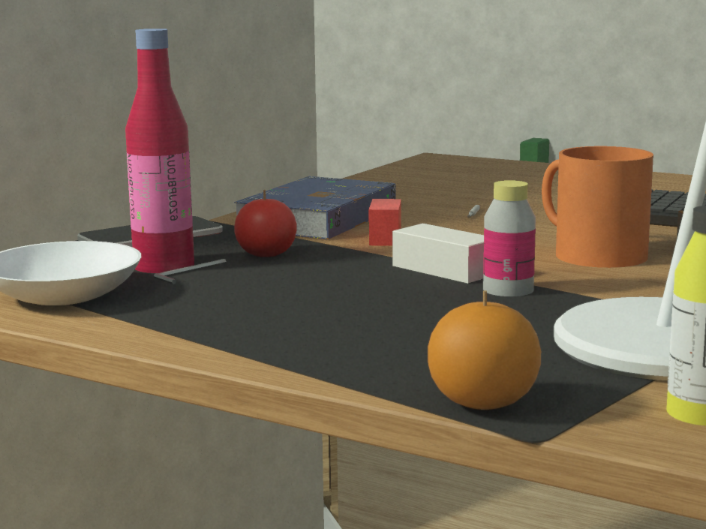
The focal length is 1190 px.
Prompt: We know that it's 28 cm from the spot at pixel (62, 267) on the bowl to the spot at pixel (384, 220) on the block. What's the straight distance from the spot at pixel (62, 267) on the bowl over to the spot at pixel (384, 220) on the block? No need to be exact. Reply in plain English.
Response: The stated value is 28 cm.

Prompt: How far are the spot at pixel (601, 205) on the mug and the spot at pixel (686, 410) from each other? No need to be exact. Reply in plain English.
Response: 33 cm

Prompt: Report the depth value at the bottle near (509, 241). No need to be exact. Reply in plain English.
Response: 88 cm from the camera.

